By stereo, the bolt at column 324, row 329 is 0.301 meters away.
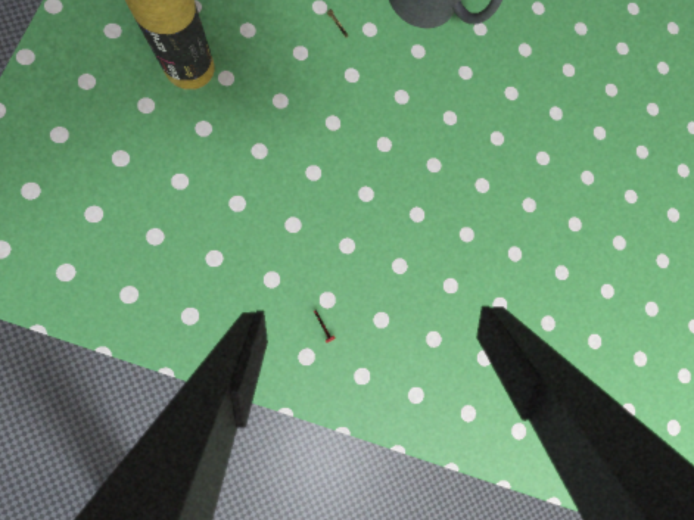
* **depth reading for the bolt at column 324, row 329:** 0.301 meters
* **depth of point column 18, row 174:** 0.282 meters
